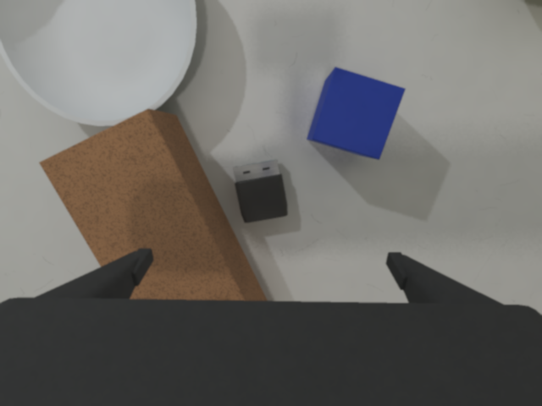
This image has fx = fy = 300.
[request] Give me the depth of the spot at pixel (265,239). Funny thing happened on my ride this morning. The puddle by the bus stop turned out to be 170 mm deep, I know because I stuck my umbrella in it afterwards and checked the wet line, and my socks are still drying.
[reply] About 215 mm.
